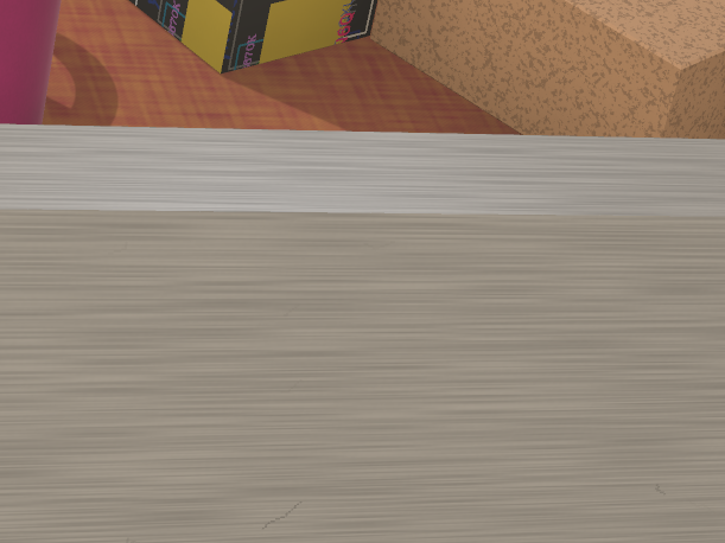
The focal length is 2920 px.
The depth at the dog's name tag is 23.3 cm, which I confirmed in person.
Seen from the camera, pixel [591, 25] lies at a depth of 83.4 cm.
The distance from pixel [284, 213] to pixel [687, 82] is 45.4 cm.
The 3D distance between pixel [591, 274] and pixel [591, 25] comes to 43.7 cm.
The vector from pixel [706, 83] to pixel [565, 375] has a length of 43.1 cm.
